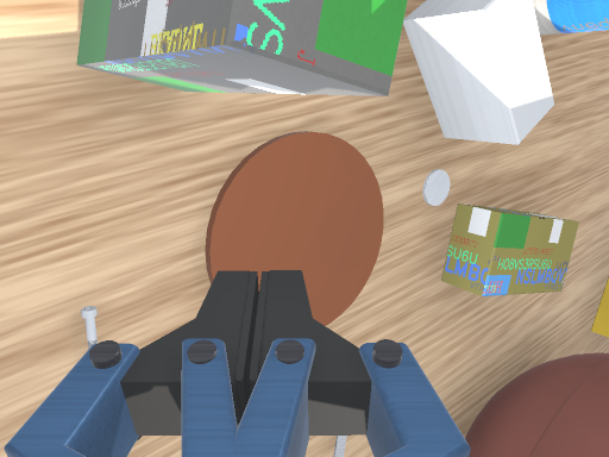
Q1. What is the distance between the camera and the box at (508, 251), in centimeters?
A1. 25.3 cm

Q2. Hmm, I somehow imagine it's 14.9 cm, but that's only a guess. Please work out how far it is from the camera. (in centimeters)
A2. 25.3 cm

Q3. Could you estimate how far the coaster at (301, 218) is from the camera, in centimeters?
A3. 20.1 cm

